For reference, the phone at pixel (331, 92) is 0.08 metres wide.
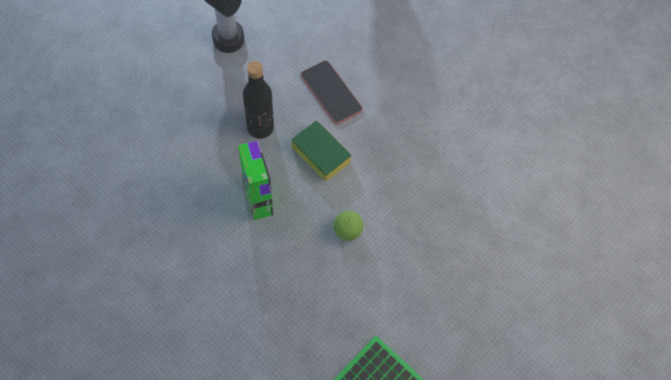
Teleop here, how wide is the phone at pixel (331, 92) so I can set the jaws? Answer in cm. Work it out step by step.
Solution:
True size ≈ 8.0 cm (your figure)
There's nothing to calculate: the width is 8.0 cm.
